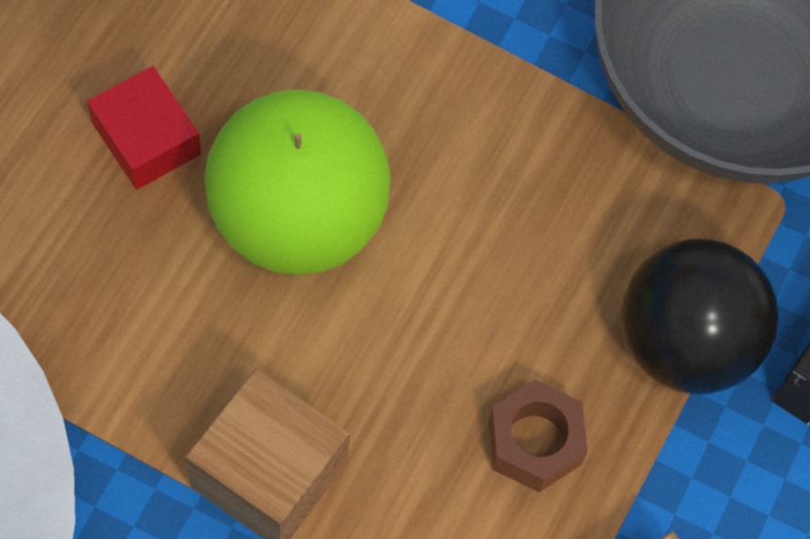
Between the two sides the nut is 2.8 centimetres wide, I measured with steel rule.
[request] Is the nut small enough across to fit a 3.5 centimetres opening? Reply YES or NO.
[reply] YES
